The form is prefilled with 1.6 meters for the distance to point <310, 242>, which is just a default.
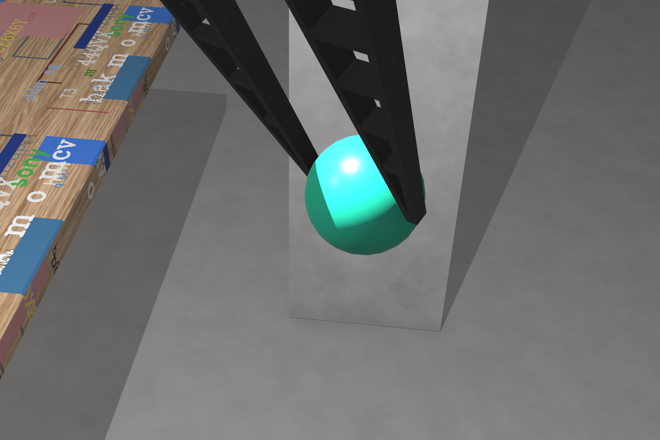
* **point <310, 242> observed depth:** 1.41 meters.
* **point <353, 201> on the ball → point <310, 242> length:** 1.13 meters.
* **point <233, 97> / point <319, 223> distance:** 1.81 meters.
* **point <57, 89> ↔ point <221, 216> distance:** 0.84 meters.
